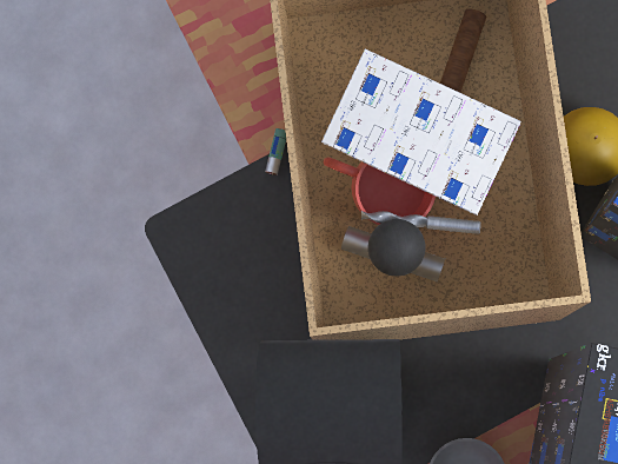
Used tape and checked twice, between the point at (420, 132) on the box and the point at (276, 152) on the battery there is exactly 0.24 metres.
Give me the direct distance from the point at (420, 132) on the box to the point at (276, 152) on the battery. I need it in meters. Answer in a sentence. It comes to 0.24 metres.
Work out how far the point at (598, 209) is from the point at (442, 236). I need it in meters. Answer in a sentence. I get 0.18 metres.
